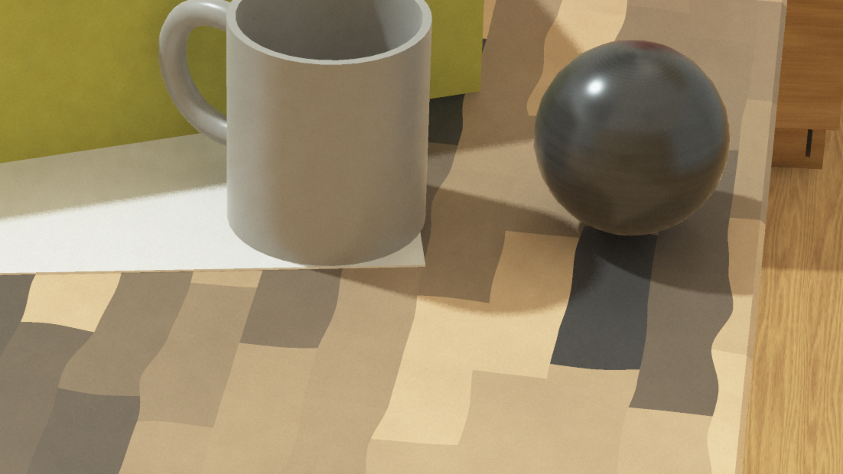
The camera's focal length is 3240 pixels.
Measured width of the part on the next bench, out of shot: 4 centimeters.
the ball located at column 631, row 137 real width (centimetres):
6.5
